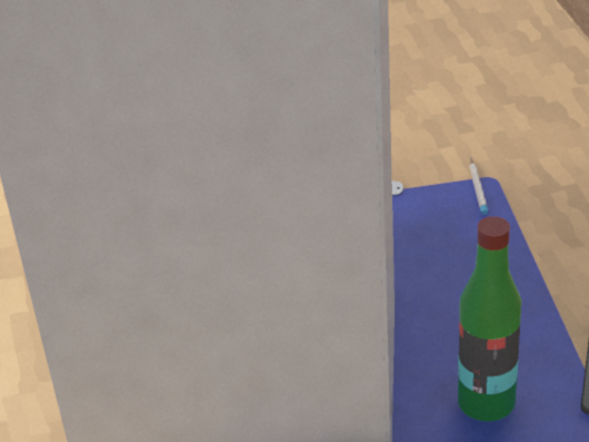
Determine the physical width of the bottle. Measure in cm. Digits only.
6
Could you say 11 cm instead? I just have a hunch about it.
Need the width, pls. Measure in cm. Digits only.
6
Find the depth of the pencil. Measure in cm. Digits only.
167
